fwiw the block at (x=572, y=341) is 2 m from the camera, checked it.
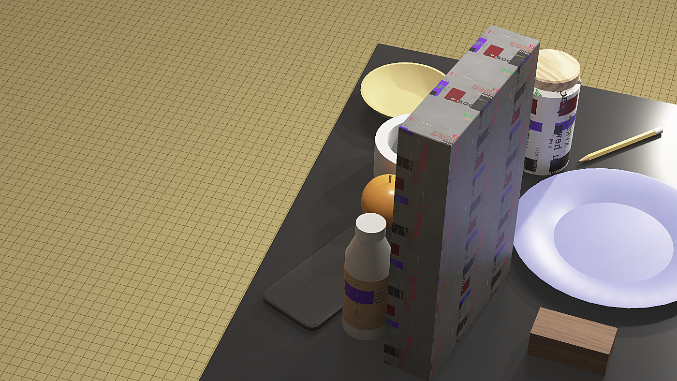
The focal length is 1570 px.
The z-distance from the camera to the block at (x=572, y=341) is 2 m.
